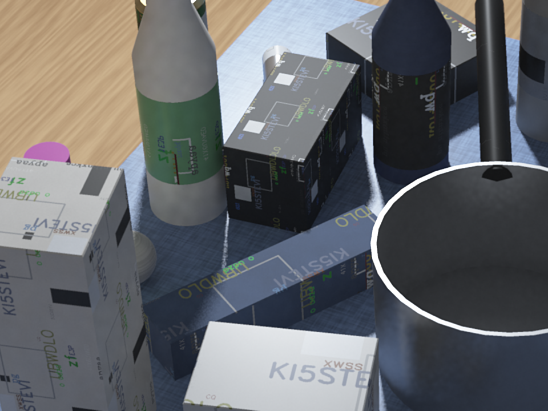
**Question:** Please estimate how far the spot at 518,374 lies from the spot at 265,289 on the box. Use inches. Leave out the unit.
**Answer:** 7.7

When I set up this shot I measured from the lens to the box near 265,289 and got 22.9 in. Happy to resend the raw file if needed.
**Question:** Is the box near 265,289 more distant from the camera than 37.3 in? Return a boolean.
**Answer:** False

